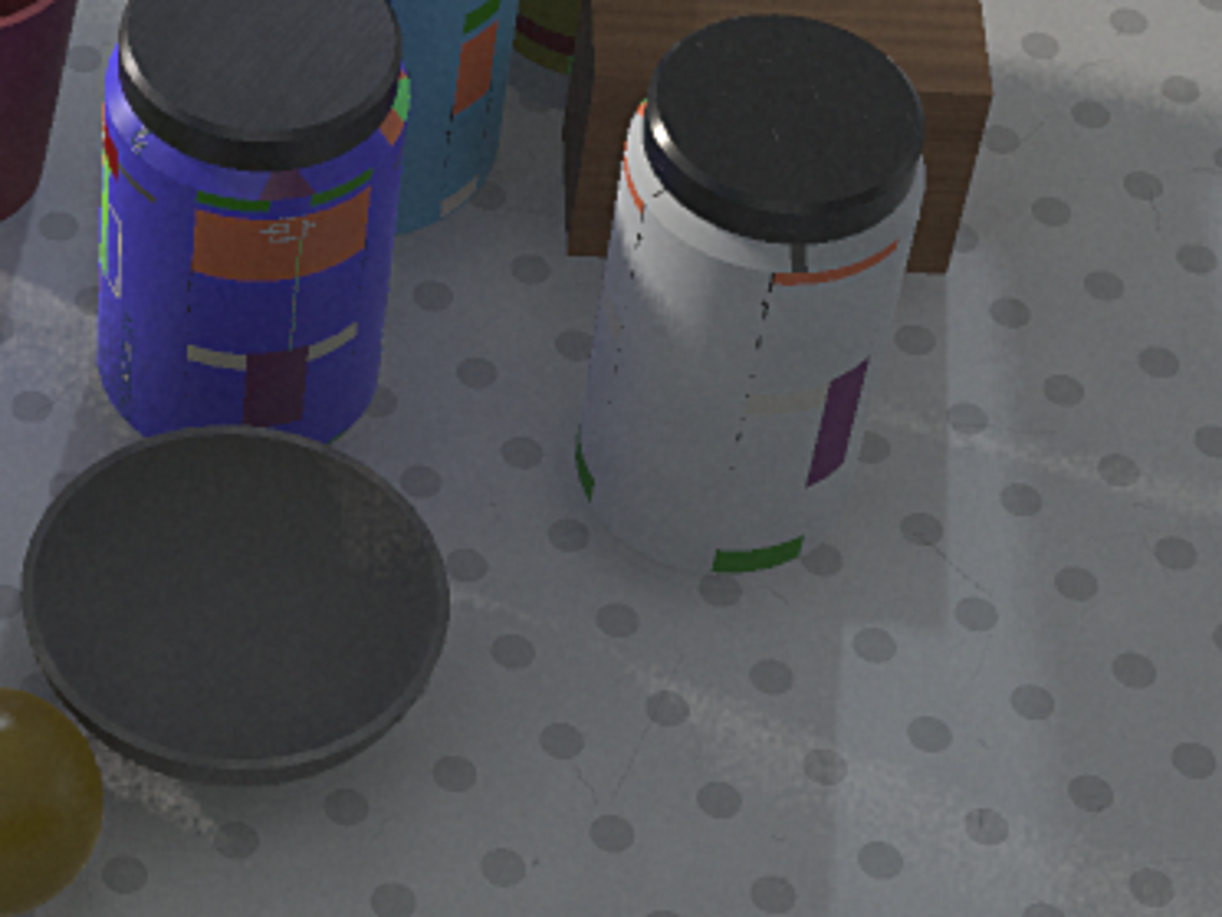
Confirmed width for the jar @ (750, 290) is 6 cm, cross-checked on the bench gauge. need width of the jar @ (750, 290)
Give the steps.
Real size ≈ 6.0 cm (as stated)
No estimate is needed, so the answer is 6.0 cm.
